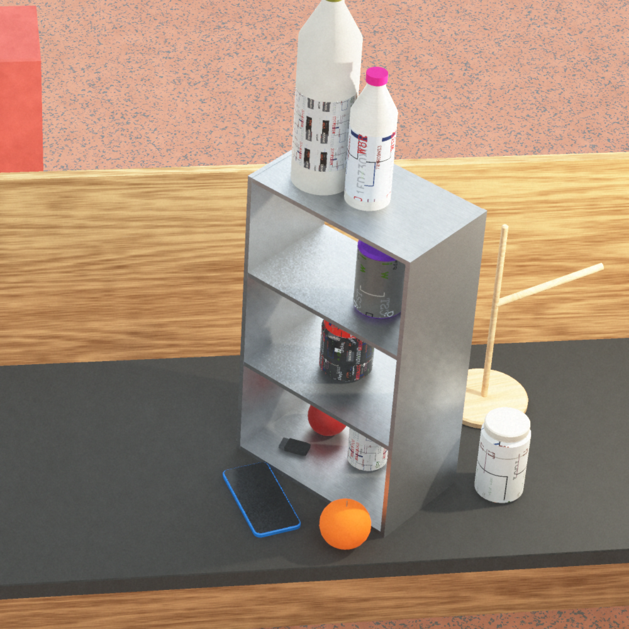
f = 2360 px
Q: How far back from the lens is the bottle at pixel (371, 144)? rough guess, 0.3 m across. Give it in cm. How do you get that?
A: Real span ≈ 6.4 cm
Opposite edges: (348, 136), (395, 140)
Apparent span = √((395 − 348)² + (140 − 136)²) = 47 px
Depth = focal length × real span ÷ apparent span = 2360 × 6.4 ÷ 47 = 321.4 cm
